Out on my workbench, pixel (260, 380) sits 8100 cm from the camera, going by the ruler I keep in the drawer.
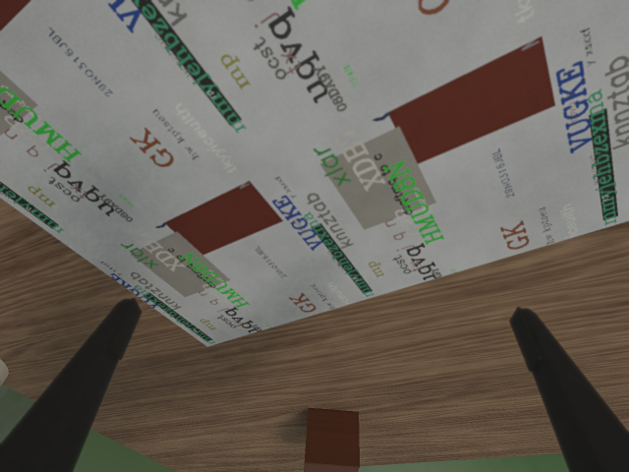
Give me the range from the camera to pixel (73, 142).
16.2 cm
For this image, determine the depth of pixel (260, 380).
8100 cm can't be right. It looks like about 30 cm.
